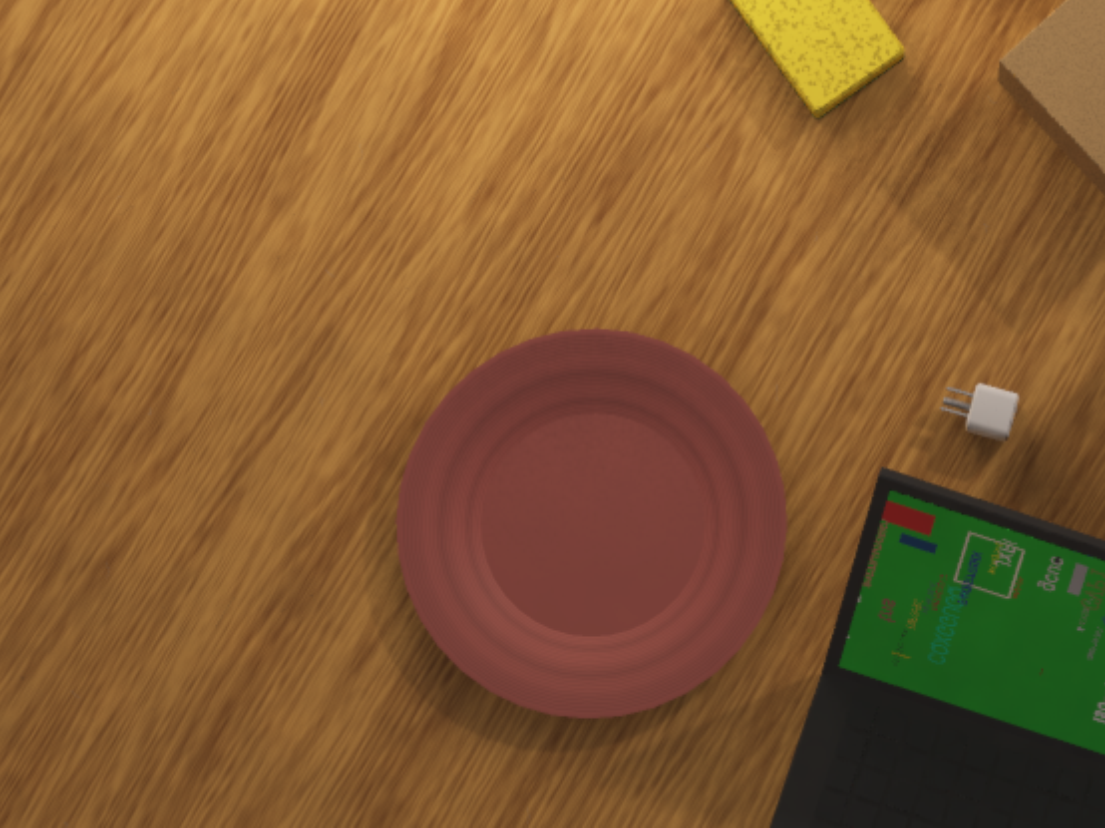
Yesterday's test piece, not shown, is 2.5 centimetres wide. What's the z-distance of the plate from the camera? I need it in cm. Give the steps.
True size ≈ 23.3 cm
Opposite edges: (397, 523), (786, 523)
Apparent size = 786 - 397 = 389 px
Focal length ≈ 6690 px
Depth = focal length × true size / apparent size = 6690 × 23.3 / 389 = 400.7 cm
